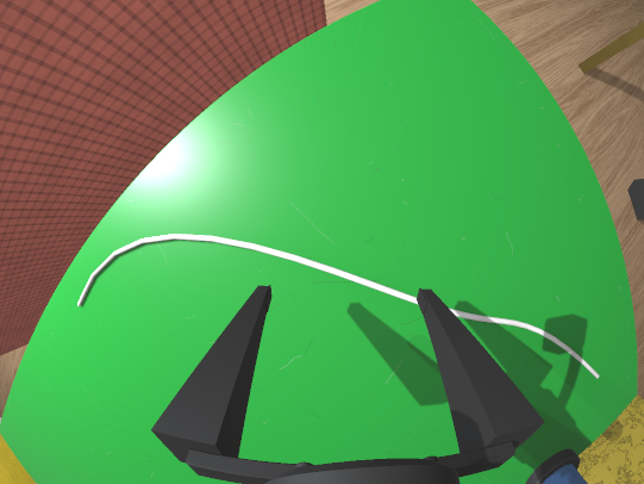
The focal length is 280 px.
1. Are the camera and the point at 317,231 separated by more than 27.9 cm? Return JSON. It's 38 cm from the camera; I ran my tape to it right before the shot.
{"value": true}
